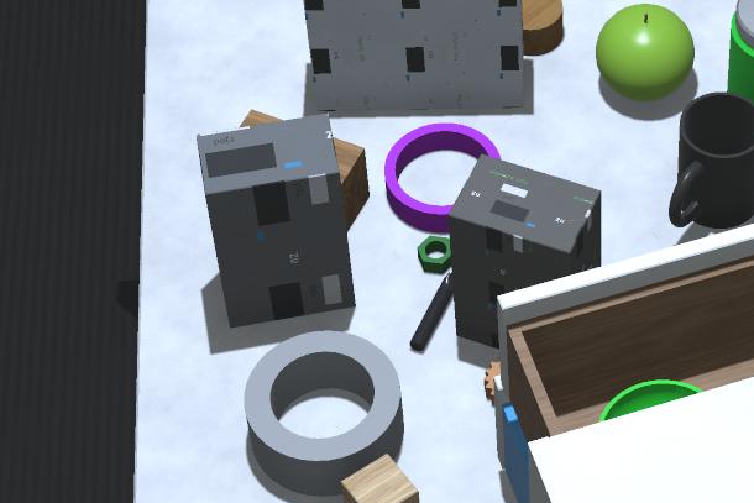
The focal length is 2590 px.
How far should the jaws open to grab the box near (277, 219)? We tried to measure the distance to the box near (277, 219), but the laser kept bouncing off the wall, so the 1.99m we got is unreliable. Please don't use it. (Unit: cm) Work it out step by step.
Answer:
Depth ≈ 189.5 cm
Endpoints: (212, 231), (343, 209)
Apparent size = √((343 - 212)² + (231 - 209)²) = 133 px
Actual size = depth × apparent size / focal length = 189.5 × 133 / 2590 = 9.7 cm
